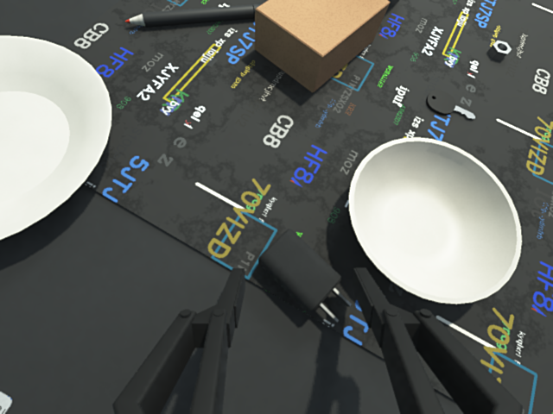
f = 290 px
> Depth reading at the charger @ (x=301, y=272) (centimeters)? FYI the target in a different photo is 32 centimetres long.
17.9 centimetres
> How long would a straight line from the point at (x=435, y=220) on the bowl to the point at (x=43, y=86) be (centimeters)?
31.6 centimetres
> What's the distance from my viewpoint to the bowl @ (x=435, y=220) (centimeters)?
21.7 centimetres
